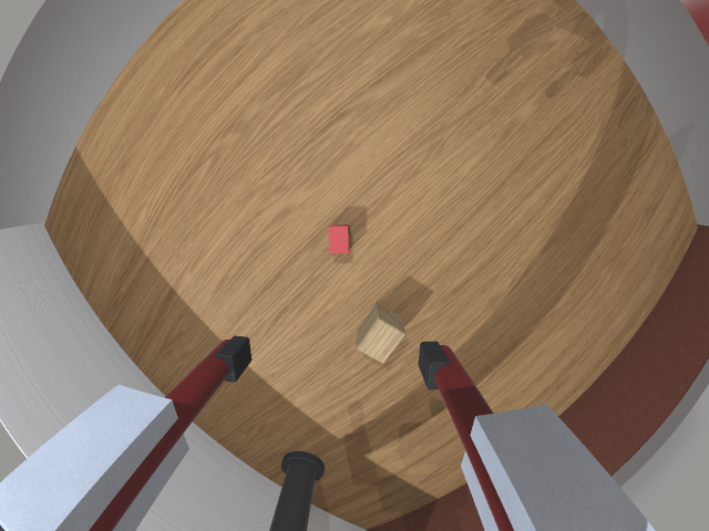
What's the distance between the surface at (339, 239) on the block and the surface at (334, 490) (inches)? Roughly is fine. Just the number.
22

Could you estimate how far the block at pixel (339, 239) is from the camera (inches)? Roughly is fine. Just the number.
15

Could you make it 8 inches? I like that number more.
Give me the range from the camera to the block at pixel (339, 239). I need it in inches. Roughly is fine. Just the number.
15

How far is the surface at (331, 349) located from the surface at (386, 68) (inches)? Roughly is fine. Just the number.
17

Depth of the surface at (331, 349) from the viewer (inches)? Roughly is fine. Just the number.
18

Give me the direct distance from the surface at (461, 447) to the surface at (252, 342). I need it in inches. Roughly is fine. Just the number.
18

